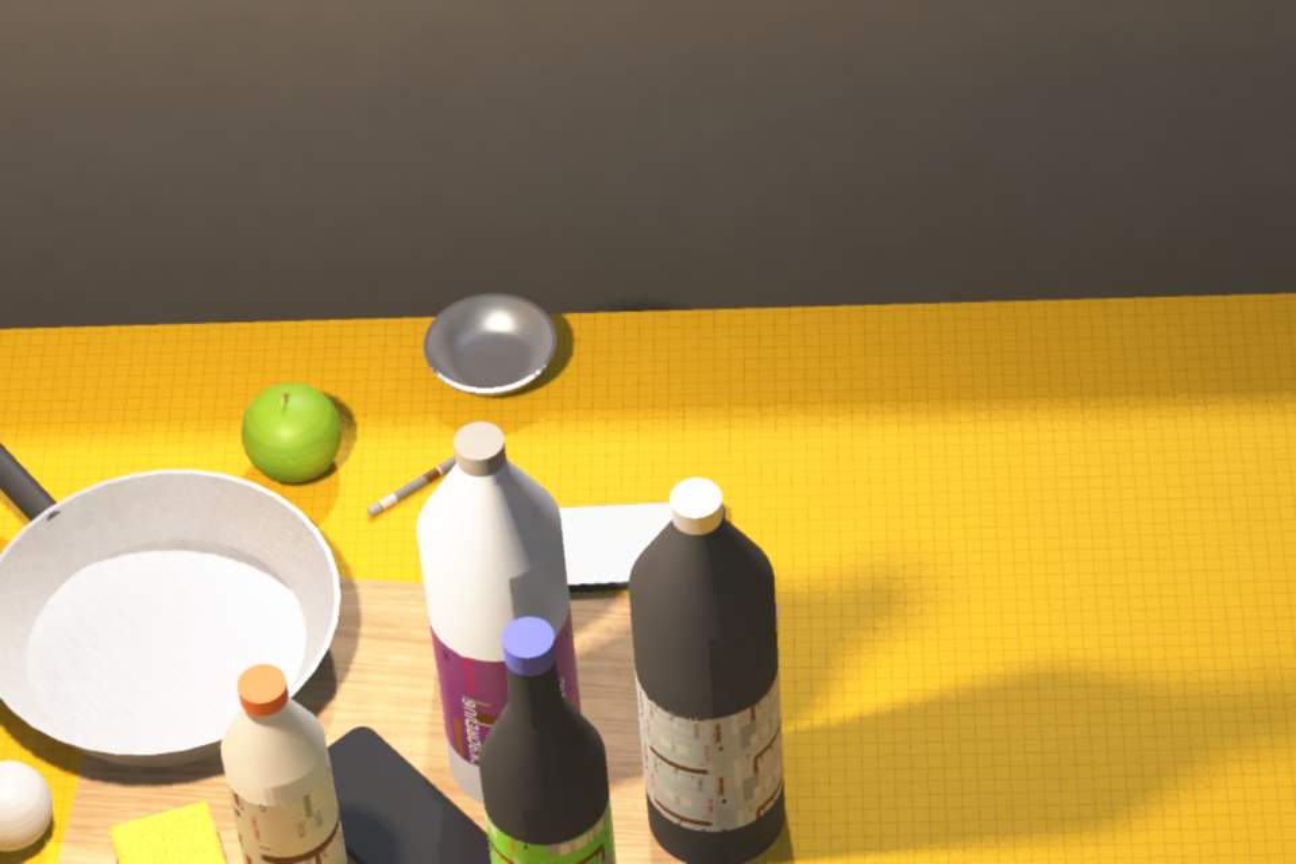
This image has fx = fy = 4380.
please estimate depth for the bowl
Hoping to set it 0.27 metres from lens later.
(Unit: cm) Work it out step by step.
Actual size ≈ 9.1 cm
Opposite edges: (424, 344), (555, 344)
Size in pixels = 555 - 424 = 131 px
Depth = focal length · actual size / size in pixels = 4380 · 9.1 / 131 = 304.3 cm
